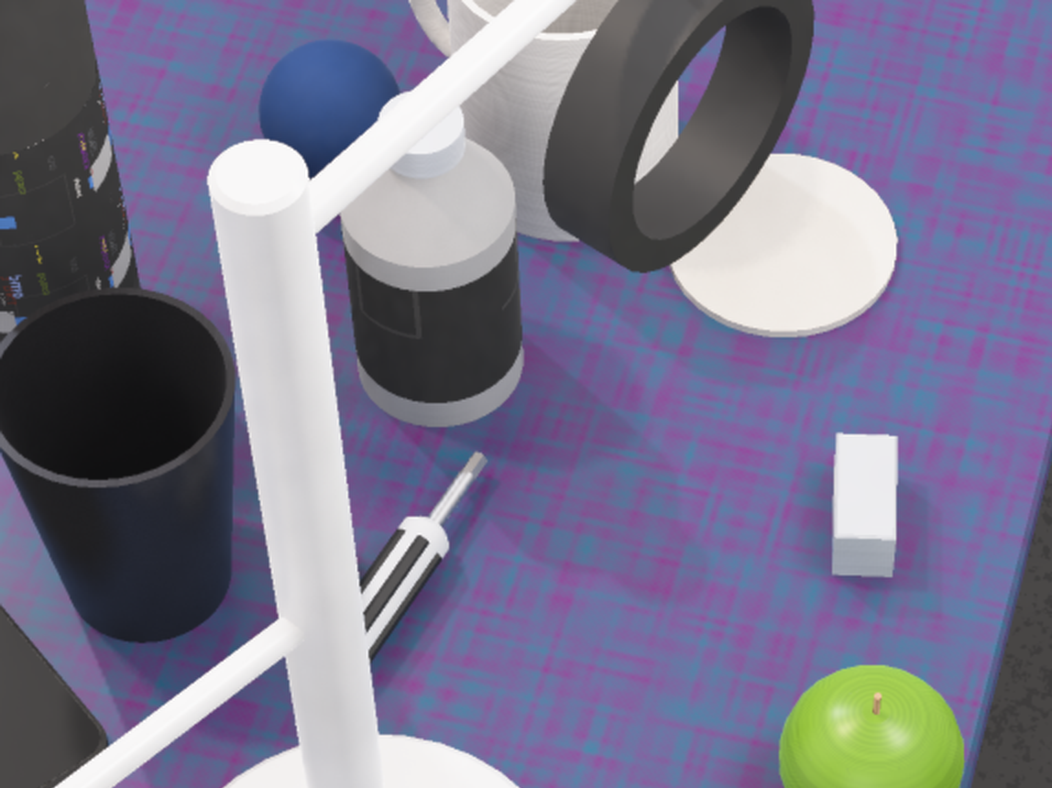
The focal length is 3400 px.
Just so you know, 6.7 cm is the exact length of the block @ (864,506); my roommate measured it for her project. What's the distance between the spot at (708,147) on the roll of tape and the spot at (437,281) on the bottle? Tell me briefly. Straight line: 27.7 cm.
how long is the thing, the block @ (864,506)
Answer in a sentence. It's 6.7 cm long.
